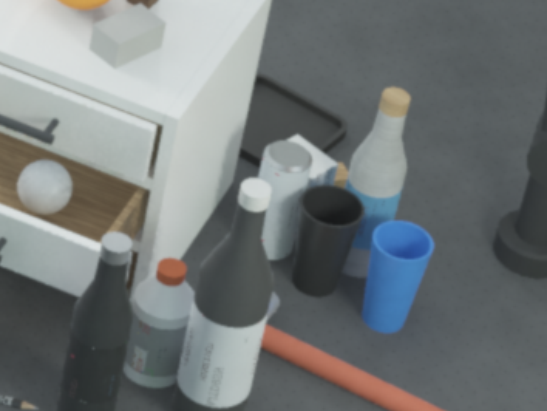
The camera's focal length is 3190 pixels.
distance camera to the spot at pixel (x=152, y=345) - 3.3 m
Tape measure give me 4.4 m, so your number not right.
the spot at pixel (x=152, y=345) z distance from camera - 4.4 m
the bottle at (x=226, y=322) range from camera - 4.3 m
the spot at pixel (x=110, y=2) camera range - 4.5 m
